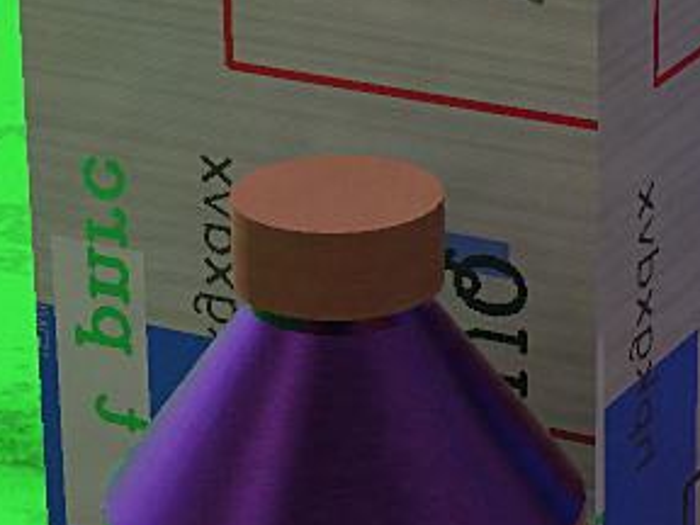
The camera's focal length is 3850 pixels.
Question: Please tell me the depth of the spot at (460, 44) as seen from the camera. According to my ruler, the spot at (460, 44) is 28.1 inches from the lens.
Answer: 28.1 inches, as you mentioned.

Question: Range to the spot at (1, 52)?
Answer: It's 142.5 inches away.

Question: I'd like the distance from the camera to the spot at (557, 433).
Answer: The camera is 28.9 inches from the spot at (557, 433).

